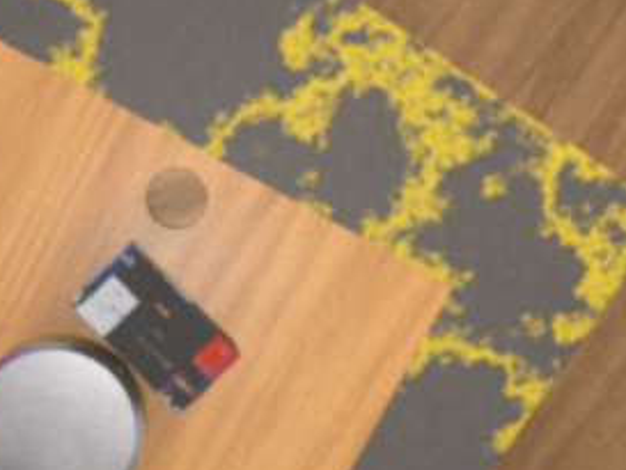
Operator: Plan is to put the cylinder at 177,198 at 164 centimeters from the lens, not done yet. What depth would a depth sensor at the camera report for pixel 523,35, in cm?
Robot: 122.3 cm
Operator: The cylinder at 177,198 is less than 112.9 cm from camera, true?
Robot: Yes
